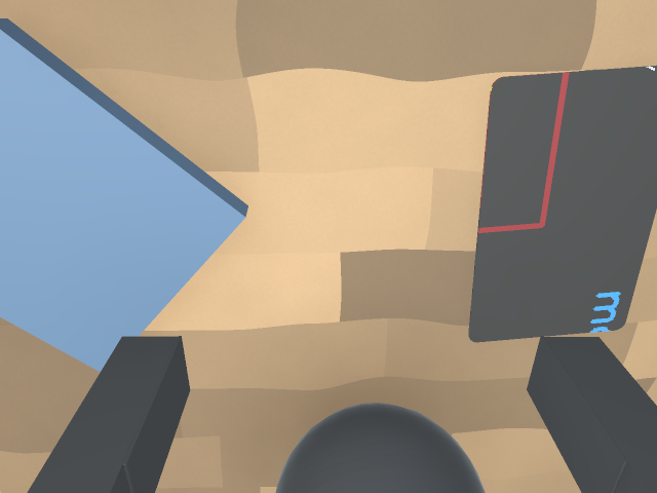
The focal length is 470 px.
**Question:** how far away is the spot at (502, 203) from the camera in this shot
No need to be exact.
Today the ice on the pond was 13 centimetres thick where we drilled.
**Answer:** Roughly 14 centimetres from the viewpoint.

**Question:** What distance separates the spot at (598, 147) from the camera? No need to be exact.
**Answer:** Maybe 13 centimetres.

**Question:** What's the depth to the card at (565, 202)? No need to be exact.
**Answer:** The depth is 14 centimetres.

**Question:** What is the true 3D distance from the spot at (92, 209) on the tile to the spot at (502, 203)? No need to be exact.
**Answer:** That's roughly 11 centimetres.

